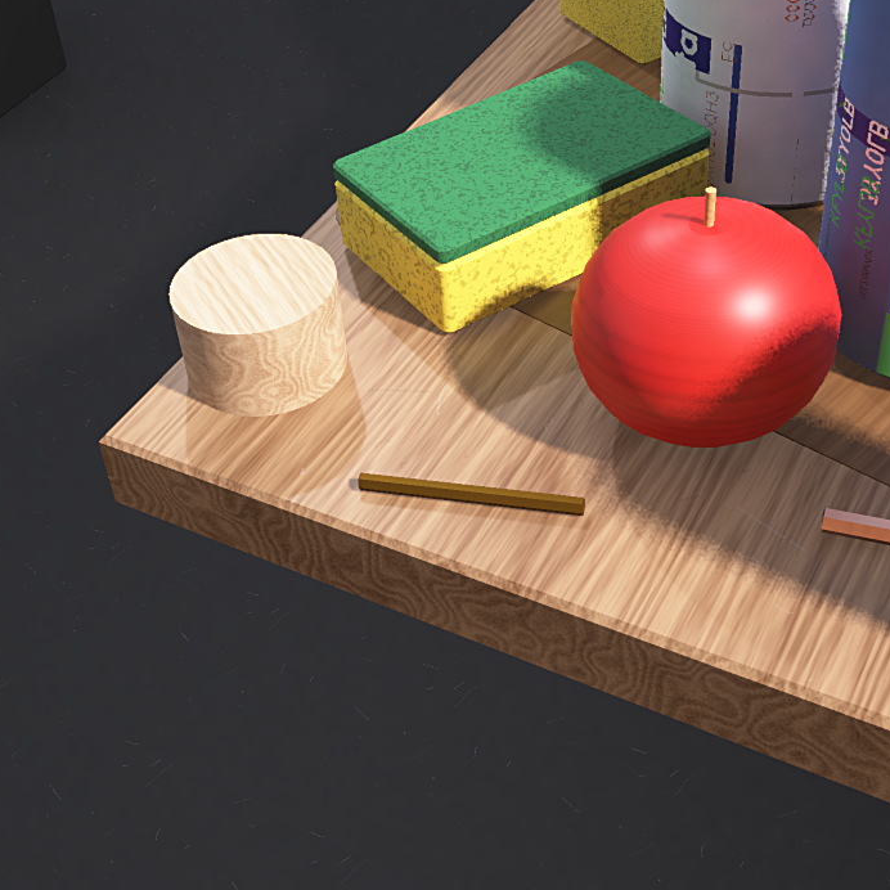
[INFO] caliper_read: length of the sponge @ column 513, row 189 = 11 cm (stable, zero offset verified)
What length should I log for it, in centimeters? 11cm end to end.
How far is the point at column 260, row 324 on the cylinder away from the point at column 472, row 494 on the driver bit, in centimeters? It comes to 7.6cm.
